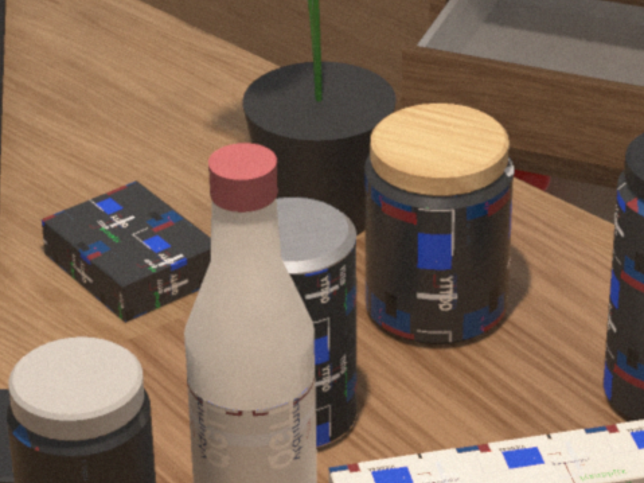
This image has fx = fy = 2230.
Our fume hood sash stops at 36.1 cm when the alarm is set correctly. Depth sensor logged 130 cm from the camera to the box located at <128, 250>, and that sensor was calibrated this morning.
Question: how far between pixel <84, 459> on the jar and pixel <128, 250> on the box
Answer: 31.8 cm.

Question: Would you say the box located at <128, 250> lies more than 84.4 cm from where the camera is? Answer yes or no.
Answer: Yes.

